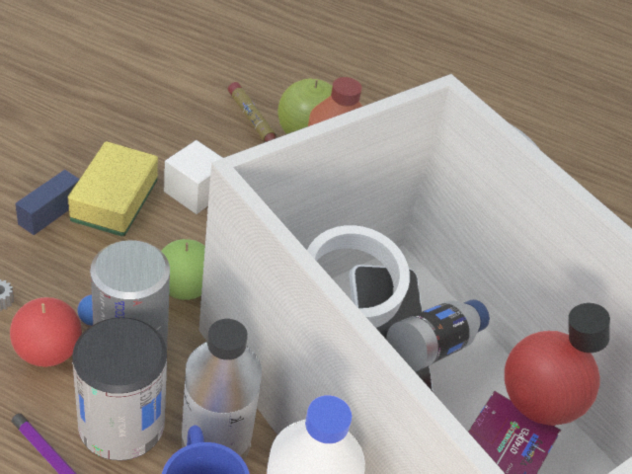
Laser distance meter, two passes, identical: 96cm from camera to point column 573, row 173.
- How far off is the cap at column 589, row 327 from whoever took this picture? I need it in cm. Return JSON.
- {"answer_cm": 62.2}
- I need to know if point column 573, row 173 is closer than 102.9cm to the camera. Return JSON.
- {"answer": true}
